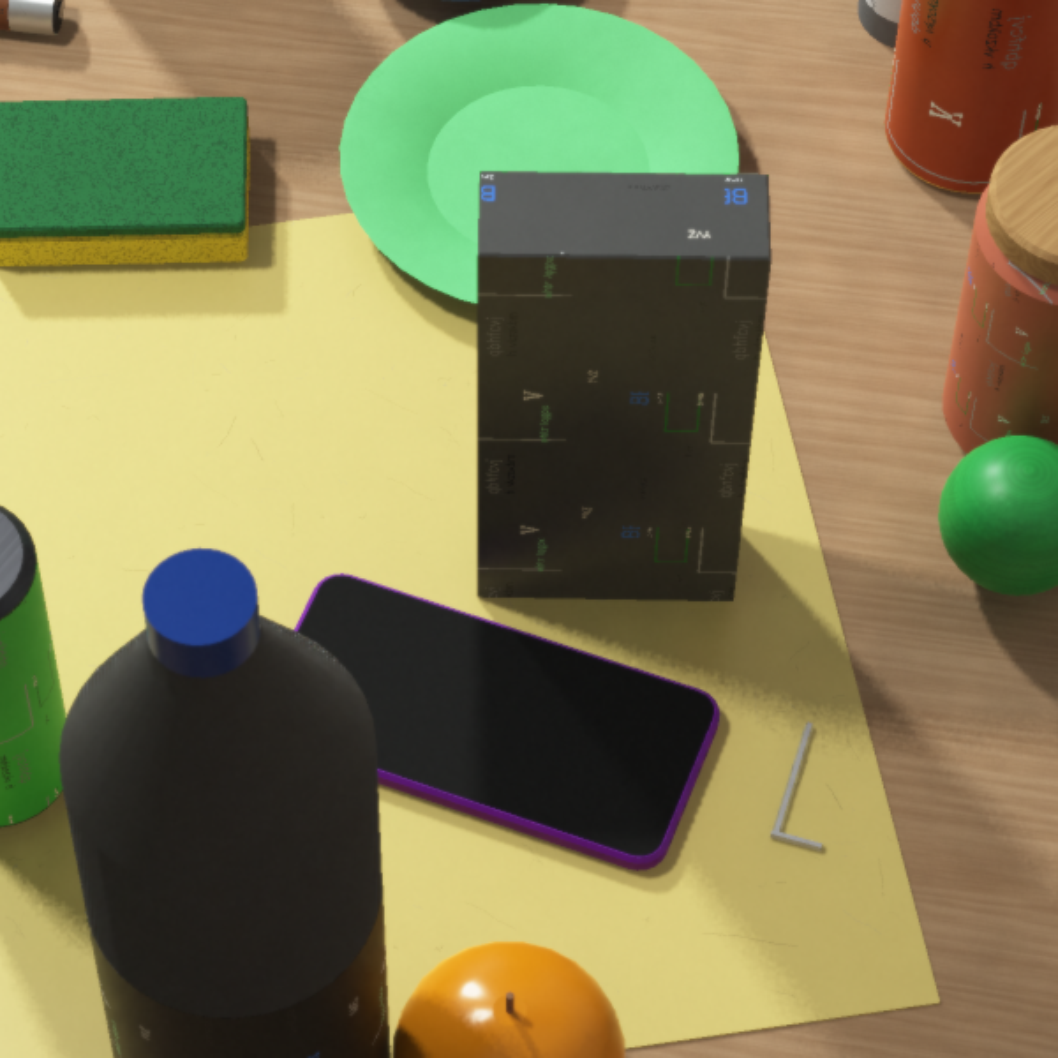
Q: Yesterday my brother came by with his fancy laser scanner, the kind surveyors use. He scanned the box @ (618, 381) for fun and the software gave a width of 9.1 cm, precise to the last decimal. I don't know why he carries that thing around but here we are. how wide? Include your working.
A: Real size ~ 9.1 cm (your figure)
So the width is 9.1 cm.
